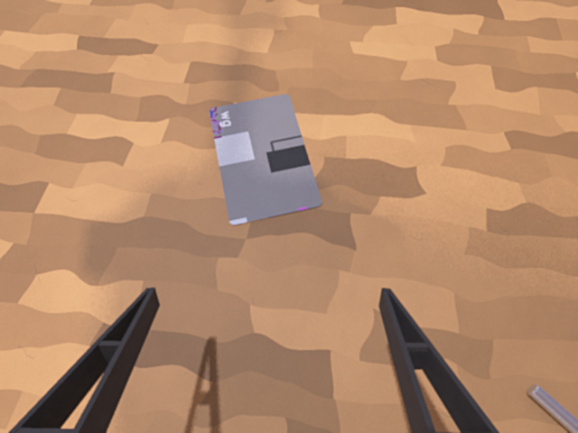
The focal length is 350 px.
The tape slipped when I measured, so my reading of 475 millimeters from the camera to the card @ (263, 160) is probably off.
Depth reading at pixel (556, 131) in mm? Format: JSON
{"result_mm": 218}
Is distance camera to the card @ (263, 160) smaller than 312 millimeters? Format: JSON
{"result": true}
